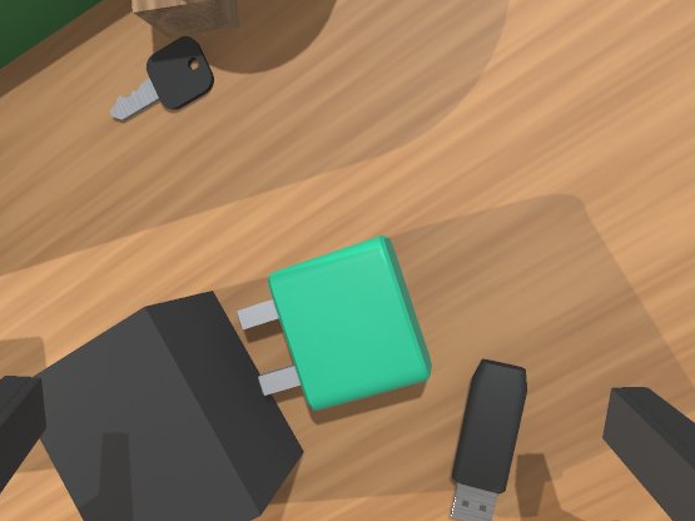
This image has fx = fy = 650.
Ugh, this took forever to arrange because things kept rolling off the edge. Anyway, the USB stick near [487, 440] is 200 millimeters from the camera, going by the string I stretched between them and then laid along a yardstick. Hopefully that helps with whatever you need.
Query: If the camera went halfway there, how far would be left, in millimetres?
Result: 100
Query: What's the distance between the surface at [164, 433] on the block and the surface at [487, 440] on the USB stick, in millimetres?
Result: 96
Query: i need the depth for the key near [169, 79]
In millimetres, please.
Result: 217
